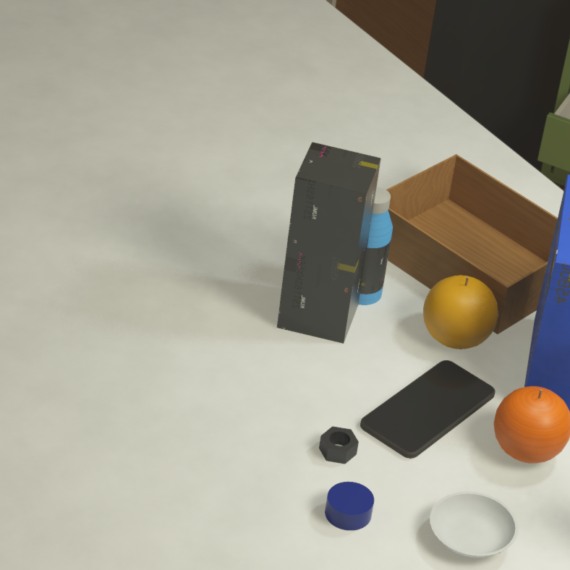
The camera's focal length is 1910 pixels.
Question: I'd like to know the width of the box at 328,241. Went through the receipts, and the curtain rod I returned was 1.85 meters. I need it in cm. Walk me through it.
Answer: Depth ≈ 190.9 cm
Endpoints: (288, 236), (366, 248)
Apparent size = √((366 − 288)² + (248 − 236)²) = 79 px
Physical size = depth × apparent size ÷ focal length = 190.9 × 79 ÷ 1910 = 7.9 cm
